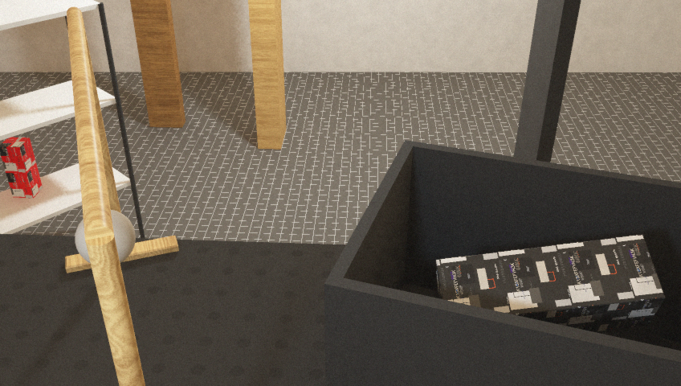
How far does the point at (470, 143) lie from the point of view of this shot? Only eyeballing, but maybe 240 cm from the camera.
About 333.4 cm
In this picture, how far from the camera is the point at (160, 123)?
About 345.6 cm
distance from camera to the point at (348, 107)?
About 368.9 cm
